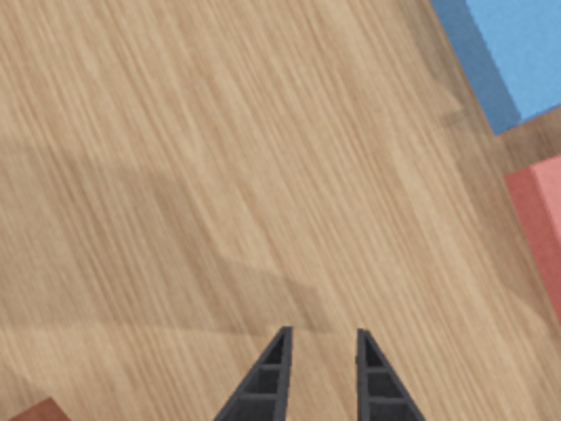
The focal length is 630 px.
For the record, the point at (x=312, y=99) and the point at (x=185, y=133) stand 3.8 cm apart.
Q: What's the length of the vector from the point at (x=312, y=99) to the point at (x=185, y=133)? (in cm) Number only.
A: 3.8
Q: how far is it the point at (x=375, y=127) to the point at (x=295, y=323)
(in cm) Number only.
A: 6.2
